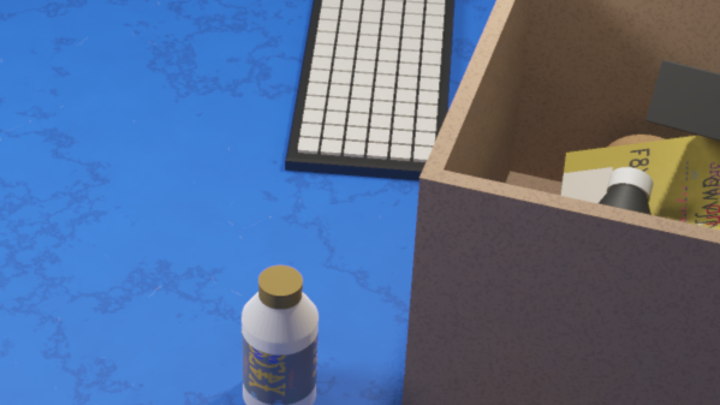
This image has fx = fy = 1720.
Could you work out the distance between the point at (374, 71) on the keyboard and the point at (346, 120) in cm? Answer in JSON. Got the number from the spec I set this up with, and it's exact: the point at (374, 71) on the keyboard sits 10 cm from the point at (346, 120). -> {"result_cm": 10}
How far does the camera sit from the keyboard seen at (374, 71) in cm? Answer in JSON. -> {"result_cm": 200.7}
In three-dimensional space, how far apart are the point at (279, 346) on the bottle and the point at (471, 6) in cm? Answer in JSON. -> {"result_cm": 73.8}
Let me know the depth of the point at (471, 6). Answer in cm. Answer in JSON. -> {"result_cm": 214.9}
